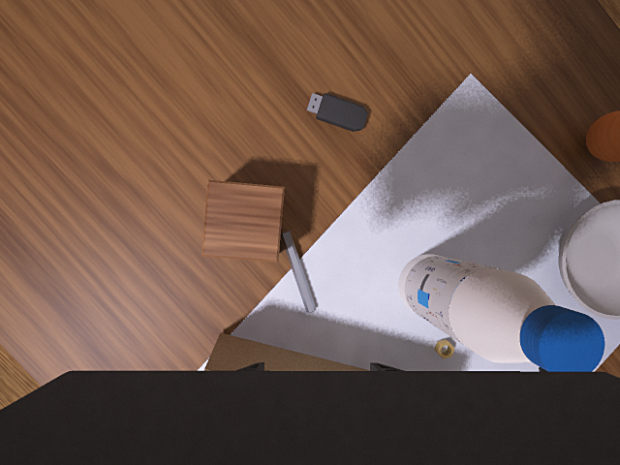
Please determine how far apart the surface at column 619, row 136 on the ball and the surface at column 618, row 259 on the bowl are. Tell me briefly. About 10.5 cm.
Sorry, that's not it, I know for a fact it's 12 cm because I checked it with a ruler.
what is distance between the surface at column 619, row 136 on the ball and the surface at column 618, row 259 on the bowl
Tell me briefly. Straight line: 12 cm.
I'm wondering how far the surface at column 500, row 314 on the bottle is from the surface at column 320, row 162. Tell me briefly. It comes to 19.8 cm.
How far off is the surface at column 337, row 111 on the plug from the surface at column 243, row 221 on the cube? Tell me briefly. I get 13.6 cm.
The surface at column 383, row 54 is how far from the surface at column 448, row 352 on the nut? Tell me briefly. It comes to 28.8 cm.
